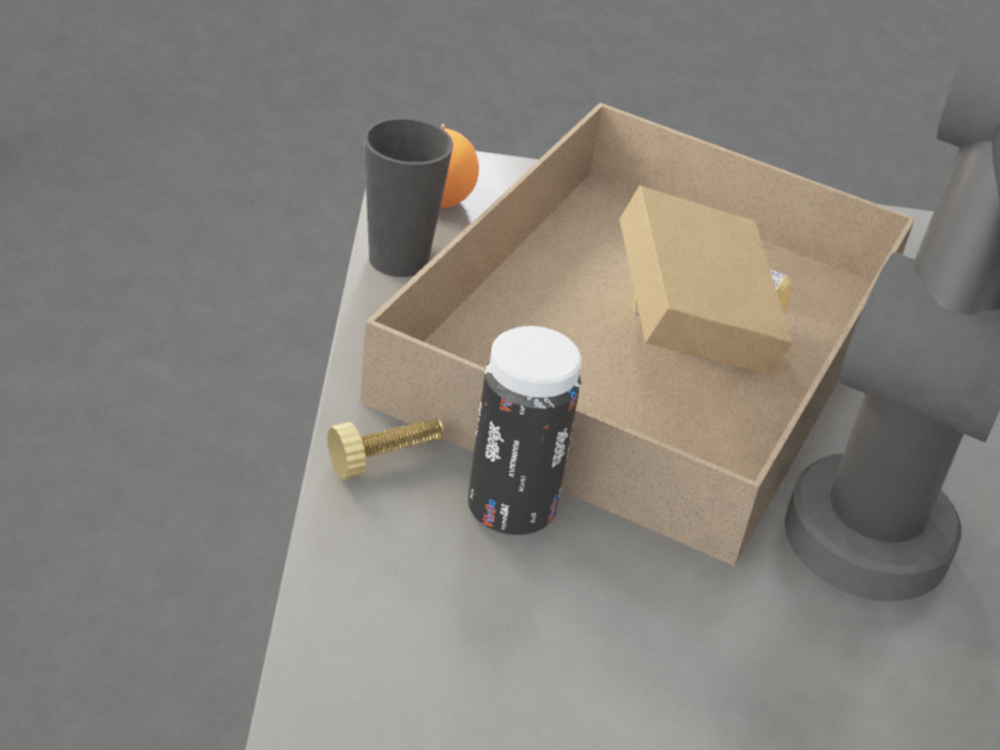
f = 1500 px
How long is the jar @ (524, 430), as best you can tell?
Roughly 5.7 inches.

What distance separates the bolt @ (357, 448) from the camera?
Roughly 40.1 inches.

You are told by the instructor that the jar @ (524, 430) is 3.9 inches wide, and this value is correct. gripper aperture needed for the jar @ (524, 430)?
3.9 inches.

